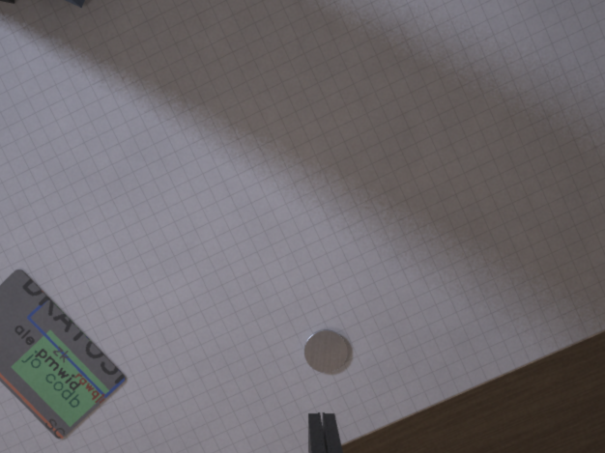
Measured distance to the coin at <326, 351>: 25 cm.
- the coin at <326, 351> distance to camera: 25 cm
